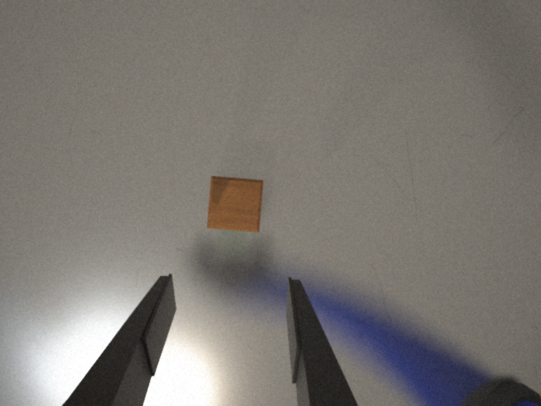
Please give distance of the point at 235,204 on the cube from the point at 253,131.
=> 50 millimetres
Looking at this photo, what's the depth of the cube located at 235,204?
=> Depth: 172 millimetres.
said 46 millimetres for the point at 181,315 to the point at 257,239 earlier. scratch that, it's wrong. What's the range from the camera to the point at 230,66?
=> It's roughly 197 millimetres from the lens.
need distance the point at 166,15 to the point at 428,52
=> Straight line: 176 millimetres.
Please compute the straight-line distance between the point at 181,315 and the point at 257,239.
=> Just about 65 millimetres.
